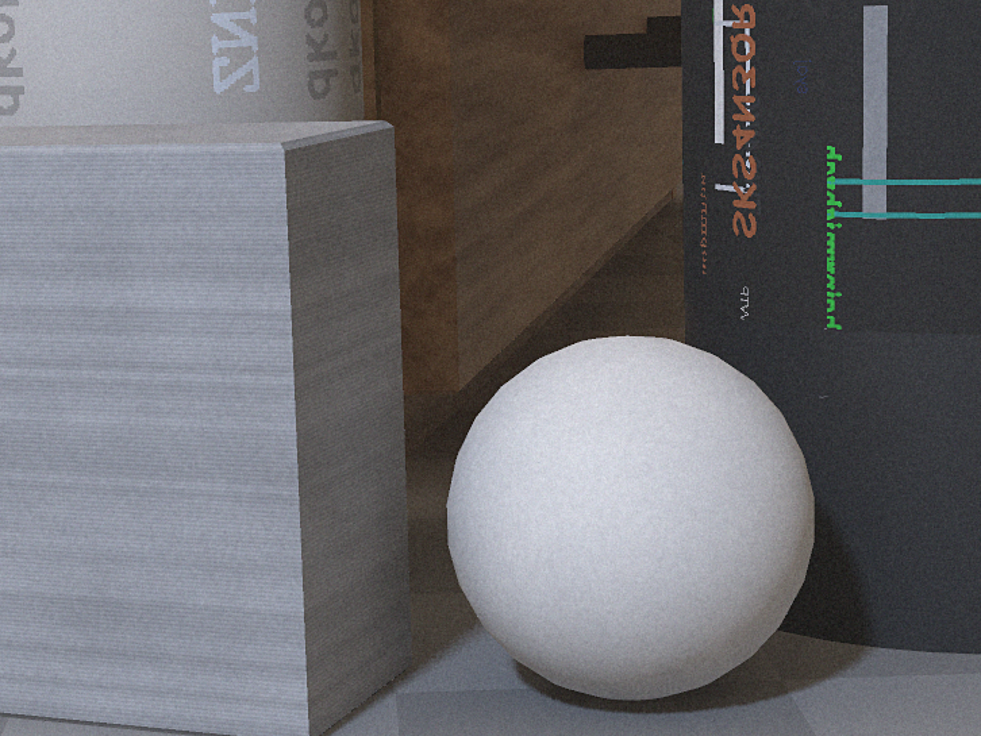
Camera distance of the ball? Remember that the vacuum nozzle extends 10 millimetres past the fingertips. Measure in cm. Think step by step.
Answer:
True size ≈ 4.1 cm
Endpoints: (447, 518), (814, 518)
Size in the image = 814 - 447 = 367 px
Focal length ≈ 2450 px
Depth = focal length * true size / size in the image = 2450 * 4.1 / 367 = 27.4 cm
